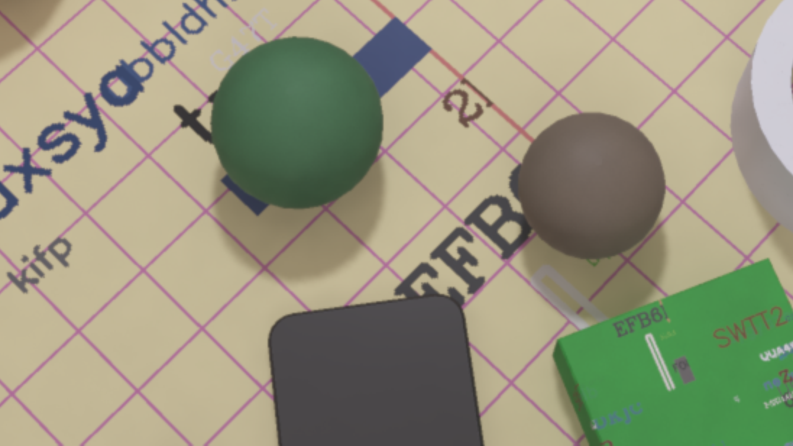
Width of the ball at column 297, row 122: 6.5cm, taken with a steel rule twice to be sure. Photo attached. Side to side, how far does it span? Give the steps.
True span = 6.5 cm (your figure)
Answer: 6.5 cm
